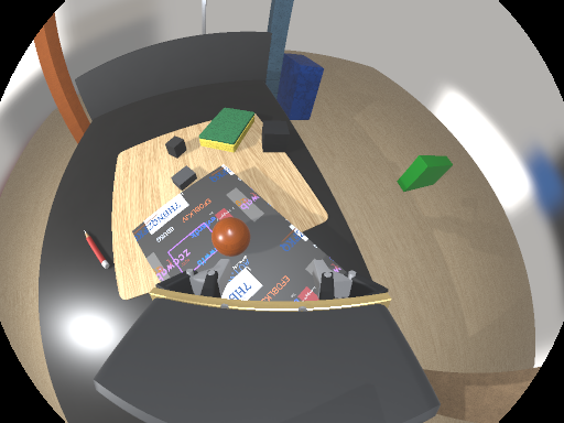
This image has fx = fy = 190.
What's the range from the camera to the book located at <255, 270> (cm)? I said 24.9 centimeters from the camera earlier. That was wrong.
18.9 centimeters from the camera.

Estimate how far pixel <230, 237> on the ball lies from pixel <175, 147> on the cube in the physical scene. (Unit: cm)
Close to 21.7 centimeters.

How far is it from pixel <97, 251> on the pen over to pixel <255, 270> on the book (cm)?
Roughly 24.5 centimeters.

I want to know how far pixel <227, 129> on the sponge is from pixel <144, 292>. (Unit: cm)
Just about 29.1 centimeters.

